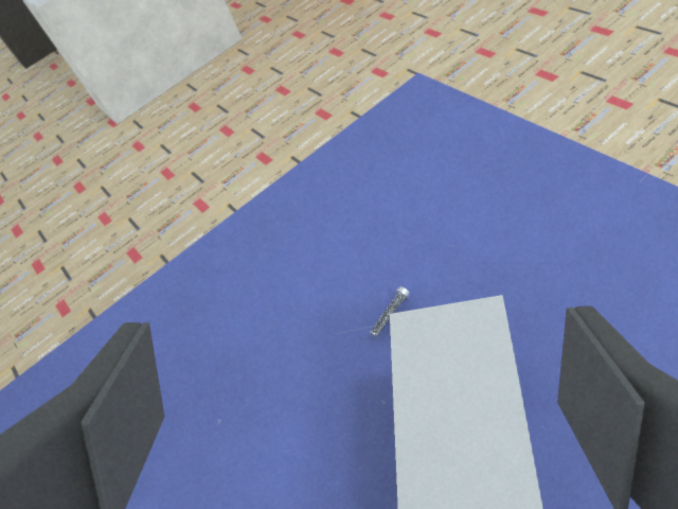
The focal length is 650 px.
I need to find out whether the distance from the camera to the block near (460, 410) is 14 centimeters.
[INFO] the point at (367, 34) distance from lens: 174 centimeters
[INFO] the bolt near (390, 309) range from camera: 35 centimeters
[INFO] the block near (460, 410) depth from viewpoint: 25 centimeters
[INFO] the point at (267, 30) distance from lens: 192 centimeters
